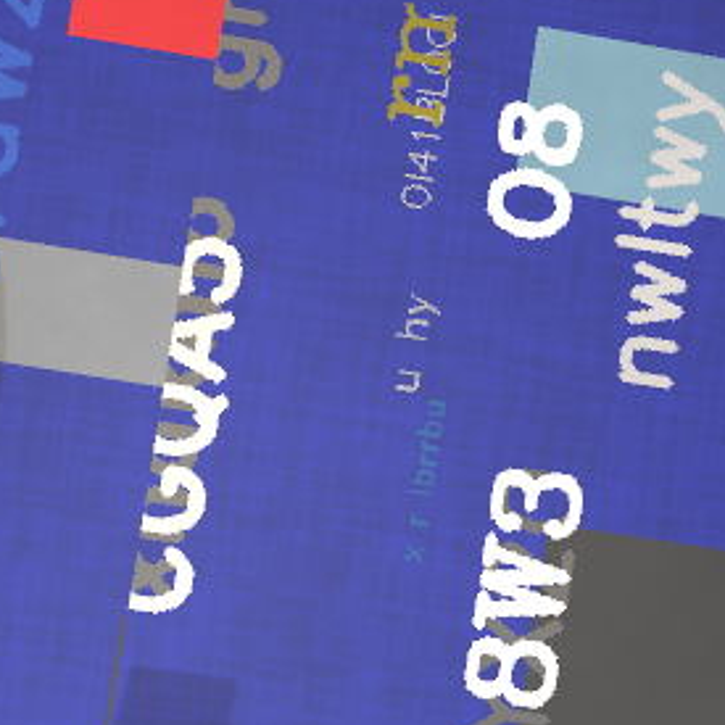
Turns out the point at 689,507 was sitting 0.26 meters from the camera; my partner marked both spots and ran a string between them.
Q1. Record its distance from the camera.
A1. 0.26 meters.

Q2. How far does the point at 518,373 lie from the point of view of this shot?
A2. It's 0.25 meters away.

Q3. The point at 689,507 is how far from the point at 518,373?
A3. I get 0.05 meters.

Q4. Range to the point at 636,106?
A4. 0.26 meters.

